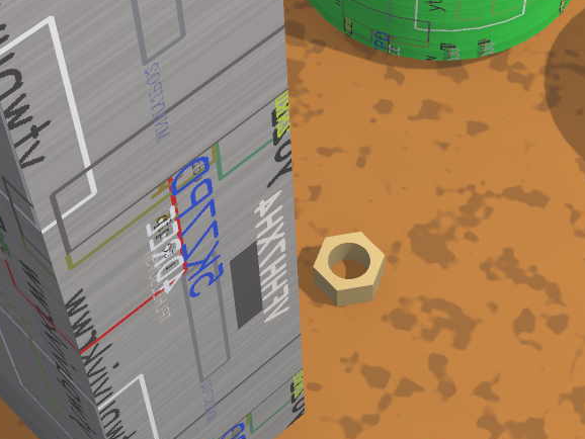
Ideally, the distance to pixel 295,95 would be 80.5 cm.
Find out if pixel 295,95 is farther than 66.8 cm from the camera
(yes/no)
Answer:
no
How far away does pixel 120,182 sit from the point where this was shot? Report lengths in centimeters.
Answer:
25 cm
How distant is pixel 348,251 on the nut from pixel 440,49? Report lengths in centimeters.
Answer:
6.6 cm
